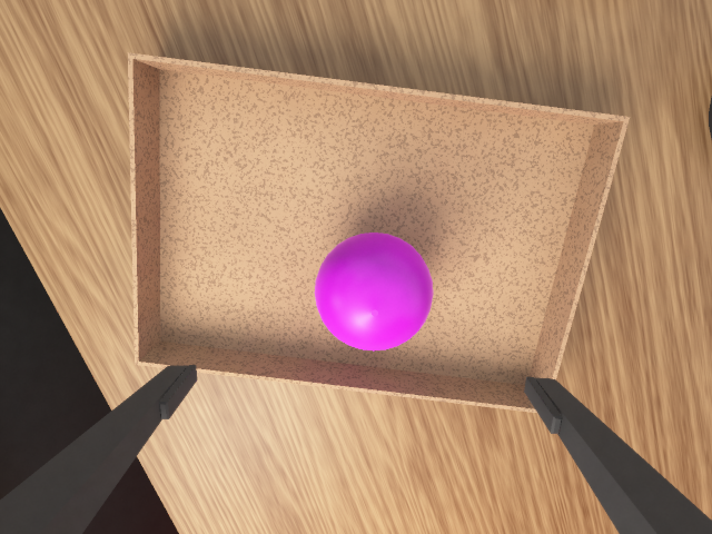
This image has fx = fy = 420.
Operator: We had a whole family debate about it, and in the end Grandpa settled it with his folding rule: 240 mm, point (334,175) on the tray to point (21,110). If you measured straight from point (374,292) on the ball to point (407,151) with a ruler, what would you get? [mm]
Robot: 119 mm
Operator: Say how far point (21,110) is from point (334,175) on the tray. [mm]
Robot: 240 mm
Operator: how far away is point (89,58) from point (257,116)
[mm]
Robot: 128 mm
